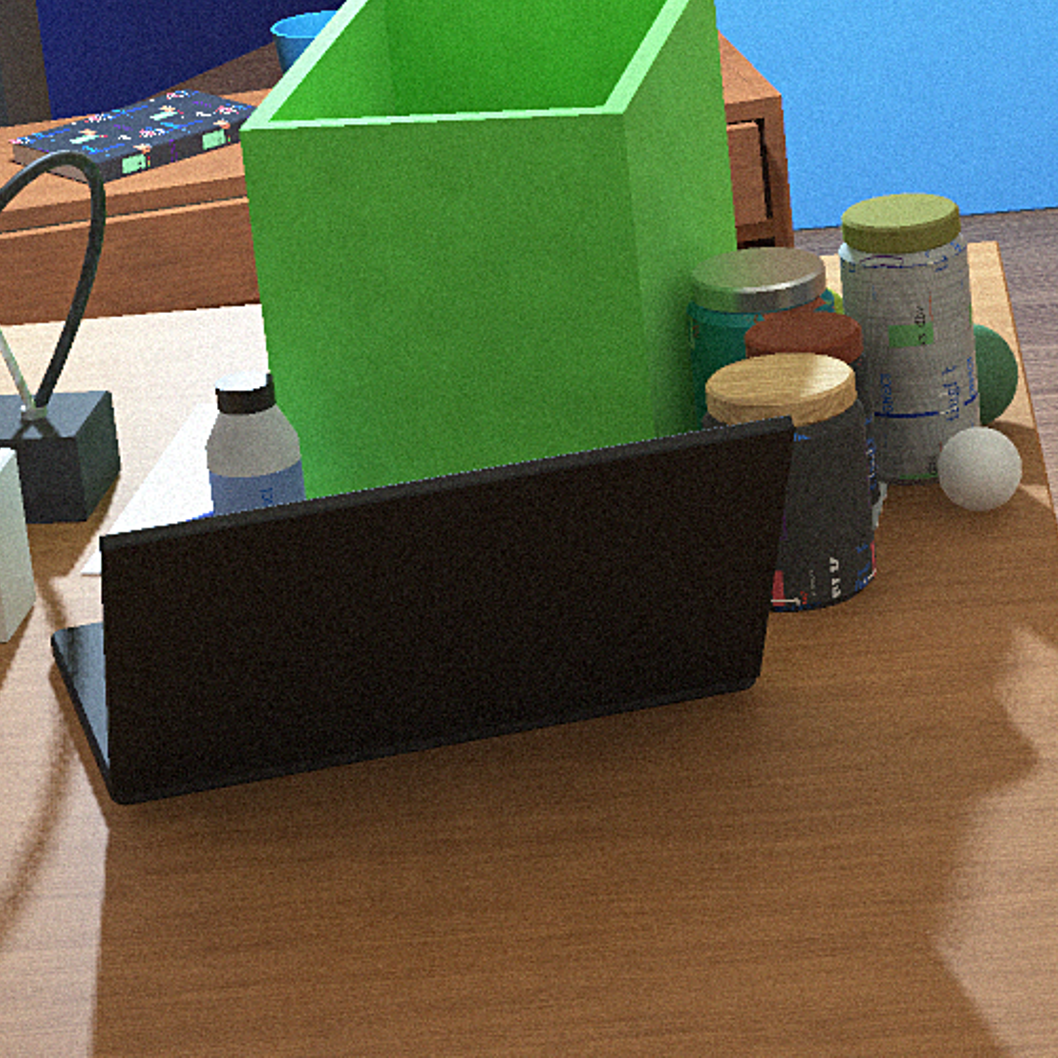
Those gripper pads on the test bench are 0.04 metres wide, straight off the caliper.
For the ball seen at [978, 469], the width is 0.04 metres.
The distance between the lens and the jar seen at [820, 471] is 2.33 metres.
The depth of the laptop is 2.16 metres.
